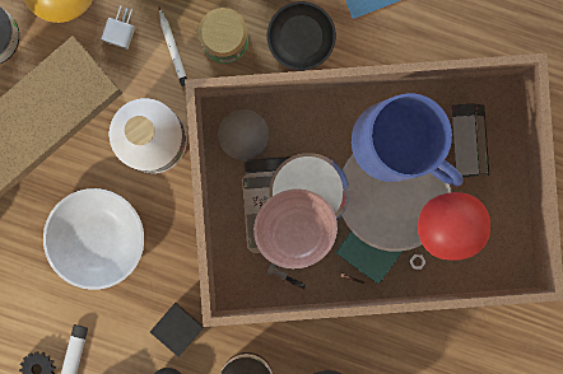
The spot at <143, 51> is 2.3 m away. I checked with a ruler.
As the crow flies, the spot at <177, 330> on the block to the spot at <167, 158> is 0.18 m.
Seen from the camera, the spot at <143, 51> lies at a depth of 2.3 m.
